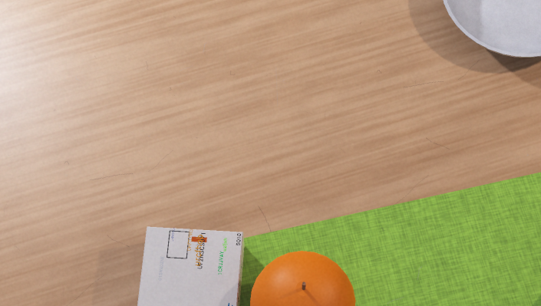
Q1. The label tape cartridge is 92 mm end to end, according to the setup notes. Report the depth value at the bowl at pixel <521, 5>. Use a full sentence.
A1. Along the camera's viewing axis, the bowl at pixel <521, 5> is 958 mm out.

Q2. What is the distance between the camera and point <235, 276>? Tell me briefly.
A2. Point <235, 276> has a depth from the camera of 828 mm.

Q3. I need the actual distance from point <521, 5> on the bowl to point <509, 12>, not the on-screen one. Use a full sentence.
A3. Measured point to point, point <521, 5> on the bowl and point <509, 12> are 12 mm apart.

